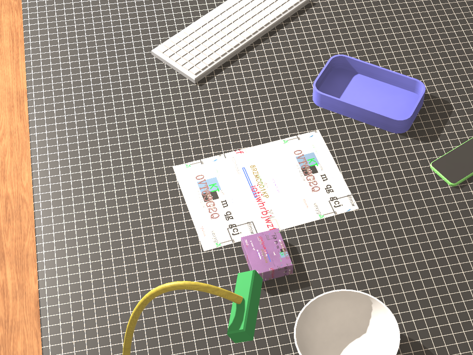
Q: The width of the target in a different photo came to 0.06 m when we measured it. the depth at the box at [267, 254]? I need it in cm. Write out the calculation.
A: True span ≈ 7.3 cm
Edges: (247, 262), (286, 248)
Span in pixels = √((286 − 247)² + (262 − 248)²) = 41 px
Focal length ≈ 980 px
Depth = focal length × true span ÷ span in pixels = 980 × 7.3 ÷ 41 = 174.5 cm
